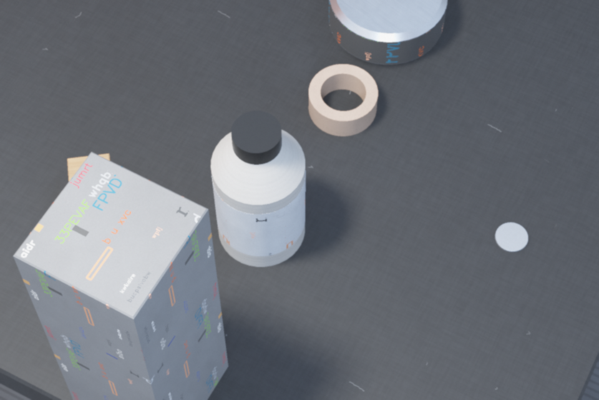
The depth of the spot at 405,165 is 883 millimetres.
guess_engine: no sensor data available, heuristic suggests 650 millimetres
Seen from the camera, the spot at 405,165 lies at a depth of 883 millimetres.
